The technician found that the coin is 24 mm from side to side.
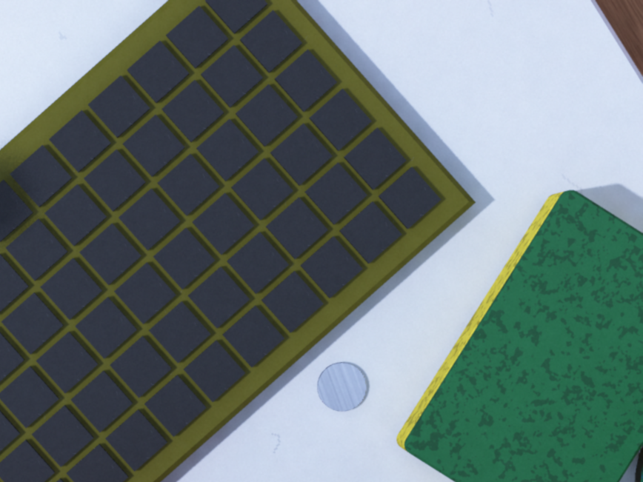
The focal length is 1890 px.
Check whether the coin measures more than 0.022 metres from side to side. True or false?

True.

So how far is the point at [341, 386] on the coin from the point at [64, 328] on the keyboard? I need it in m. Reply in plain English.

The point at [341, 386] on the coin and the point at [64, 328] on the keyboard are 0.139 metres apart.

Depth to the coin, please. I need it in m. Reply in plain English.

Seen from the camera, the coin lies at a depth of 0.93 metres.

